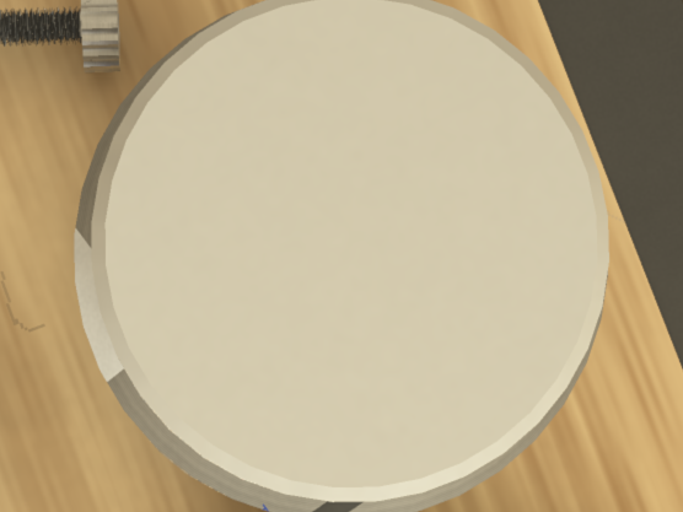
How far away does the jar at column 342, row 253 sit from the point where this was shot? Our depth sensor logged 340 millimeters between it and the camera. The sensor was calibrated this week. 340 millimeters.
